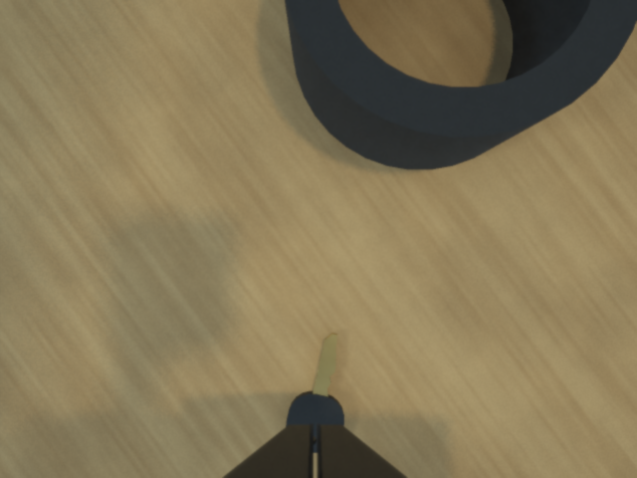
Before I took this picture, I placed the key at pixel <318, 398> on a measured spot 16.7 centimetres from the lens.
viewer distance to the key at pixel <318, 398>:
16.7 centimetres
